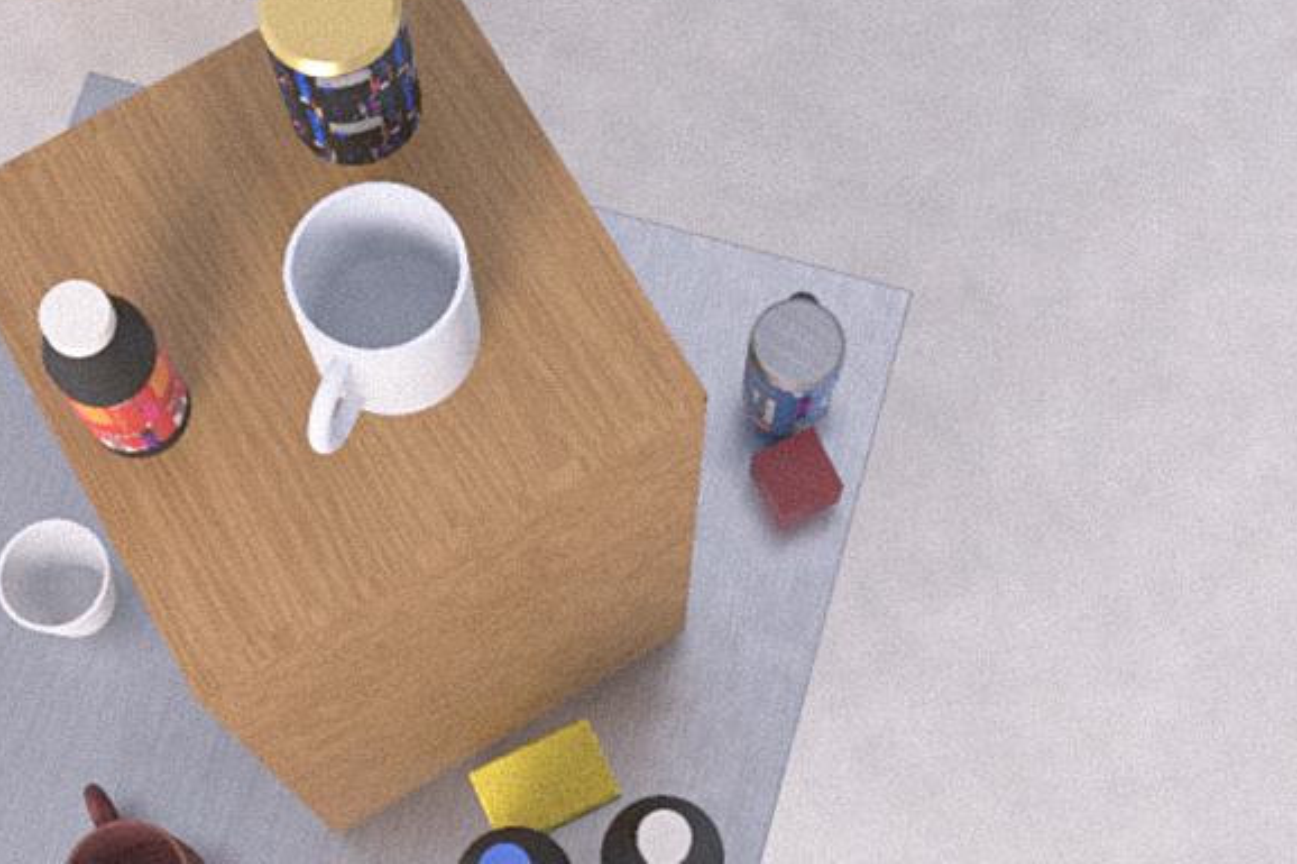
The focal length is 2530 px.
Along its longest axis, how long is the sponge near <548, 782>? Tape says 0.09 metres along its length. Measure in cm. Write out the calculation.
True size: about 9.0 cm (your figure)
So the length is 9.0 cm.
